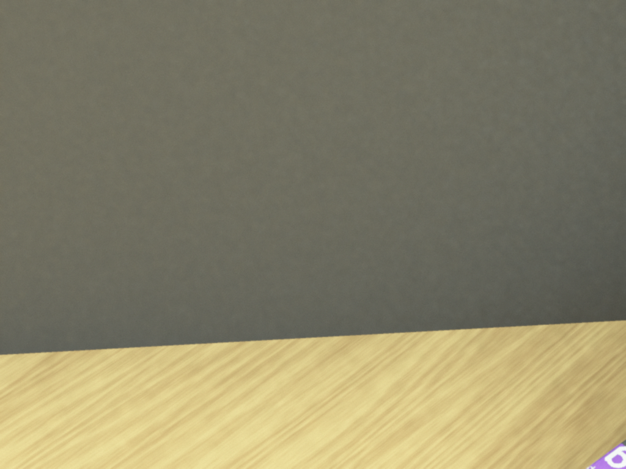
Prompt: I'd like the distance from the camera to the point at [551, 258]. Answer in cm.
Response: Roughly 61.9 cm

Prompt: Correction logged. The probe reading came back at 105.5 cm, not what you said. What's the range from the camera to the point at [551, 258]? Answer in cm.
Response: 105.5 cm

